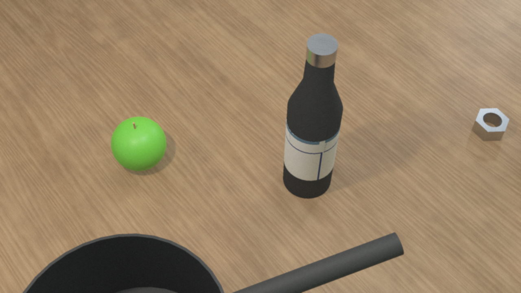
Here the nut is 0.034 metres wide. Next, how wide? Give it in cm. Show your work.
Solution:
True size ≈ 3.4 cm, as given
So the width is 3.4 cm.
